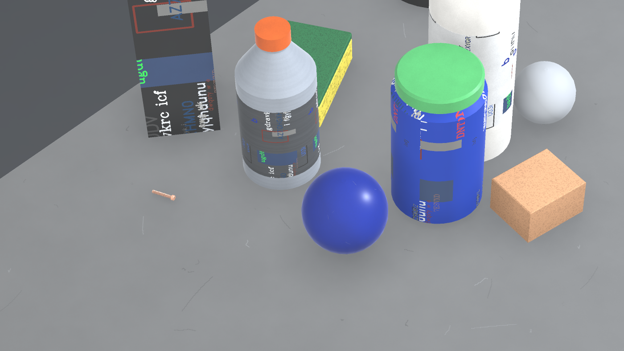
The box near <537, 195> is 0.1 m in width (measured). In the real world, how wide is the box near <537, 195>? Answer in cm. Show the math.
Real size ≈ 10.0 cm (given)
No estimate is needed, so the answer is 10.0 cm.
